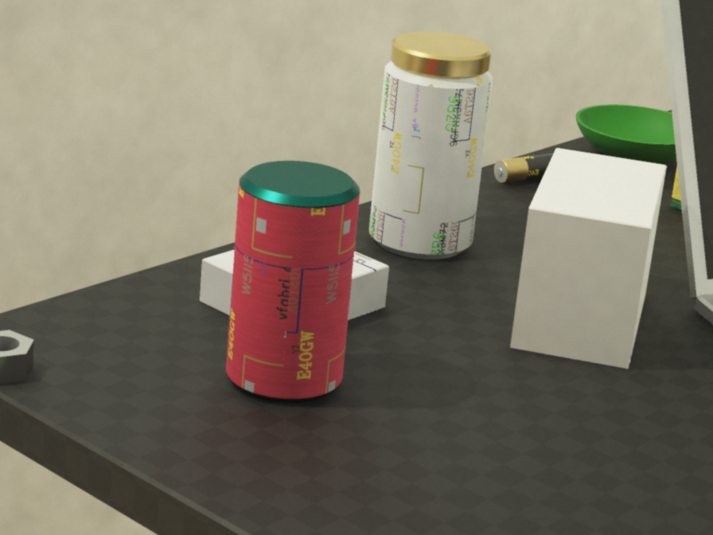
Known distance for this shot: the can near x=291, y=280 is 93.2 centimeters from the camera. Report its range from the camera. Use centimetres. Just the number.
93.2
